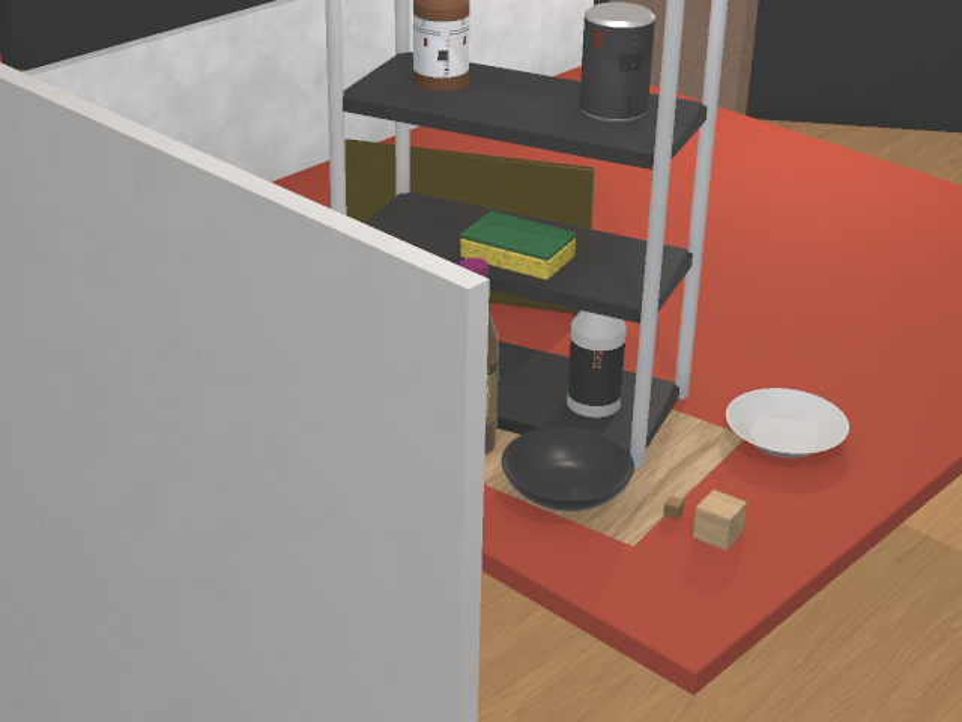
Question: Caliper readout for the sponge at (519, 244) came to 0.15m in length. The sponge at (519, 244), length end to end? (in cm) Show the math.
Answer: Actual span ≈ 15.0 cm (from the question)
So the length is 15.0 cm.
